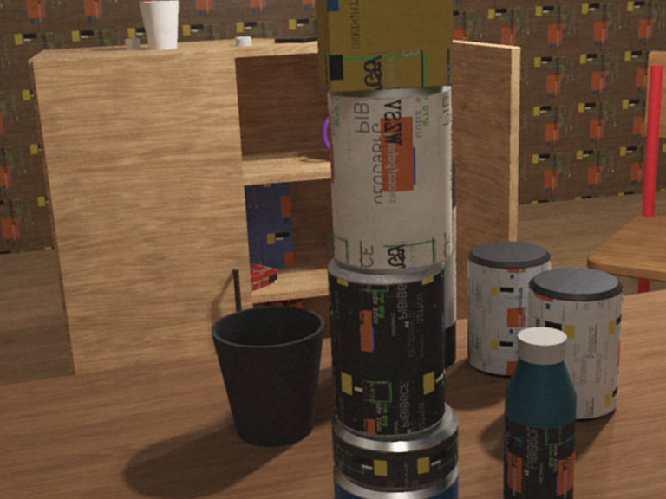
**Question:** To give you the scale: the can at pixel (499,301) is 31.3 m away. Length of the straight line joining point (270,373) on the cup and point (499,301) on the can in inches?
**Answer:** 9 inches

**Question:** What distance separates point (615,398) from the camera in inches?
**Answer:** 29.2 inches

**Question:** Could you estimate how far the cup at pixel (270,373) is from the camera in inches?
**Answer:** 27 inches

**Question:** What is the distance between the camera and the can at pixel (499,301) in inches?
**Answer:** About 31.3 inches, going by the photo. Is 31.3 m a typo?

